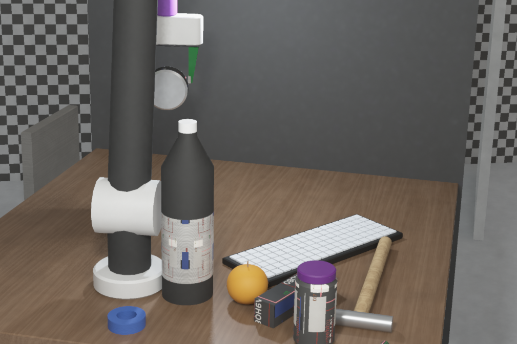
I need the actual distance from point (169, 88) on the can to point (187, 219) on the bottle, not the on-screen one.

Roughly 0.42 m

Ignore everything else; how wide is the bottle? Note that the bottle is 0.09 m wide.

0.09 m

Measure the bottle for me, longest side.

Roughly 0.34 m

